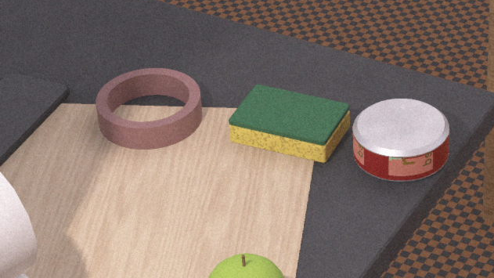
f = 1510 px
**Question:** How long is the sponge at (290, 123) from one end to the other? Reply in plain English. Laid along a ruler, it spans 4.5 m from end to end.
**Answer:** 4.5 m can't be right. It looks like about 0.1 m.

